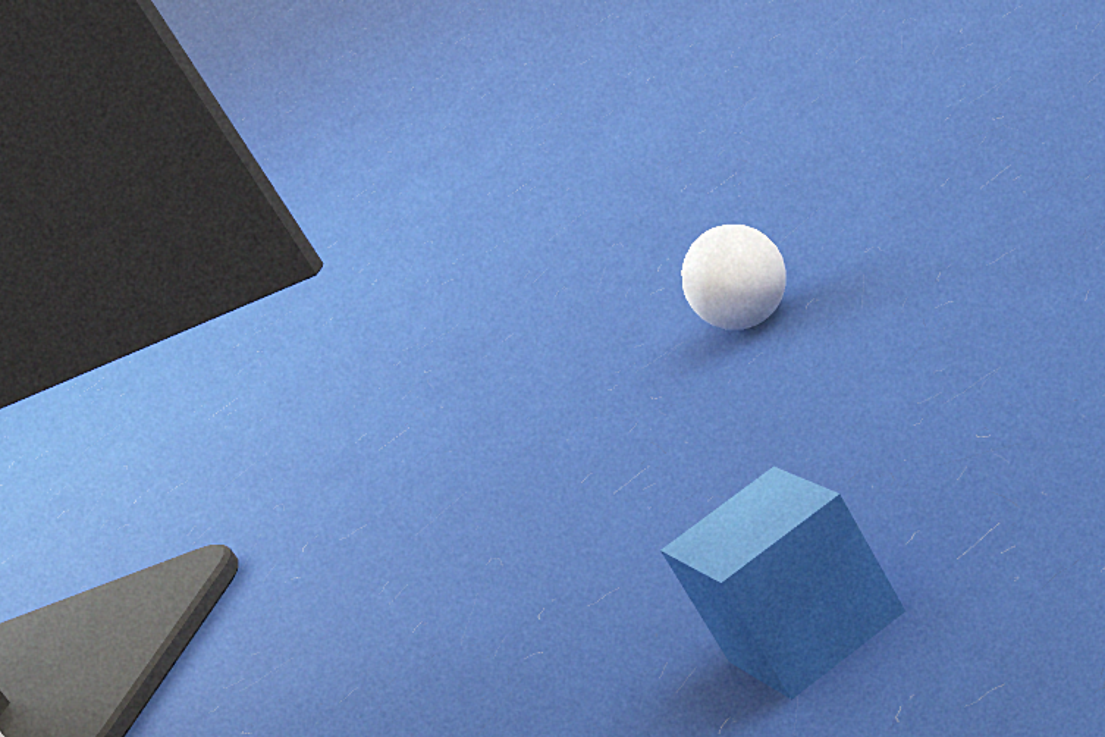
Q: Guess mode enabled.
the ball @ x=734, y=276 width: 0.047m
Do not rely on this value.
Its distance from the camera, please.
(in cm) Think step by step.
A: True span ≈ 4.2 cm
Opposite edges: (697, 240), (771, 314)
Span in the image = √((771 - 697)² + (314 - 240)²) = 105 px
Focal length ≈ 2310 px
Distance from the camera = focal length × true span / span in the image = 2310 × 4.2 / 105 = 92.4 cm
